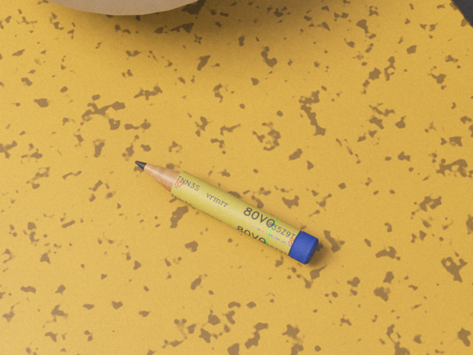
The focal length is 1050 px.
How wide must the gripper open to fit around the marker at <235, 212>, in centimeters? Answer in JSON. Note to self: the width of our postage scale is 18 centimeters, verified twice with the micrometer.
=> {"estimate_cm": 1.4}
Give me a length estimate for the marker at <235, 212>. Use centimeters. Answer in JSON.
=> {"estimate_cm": 10.1}
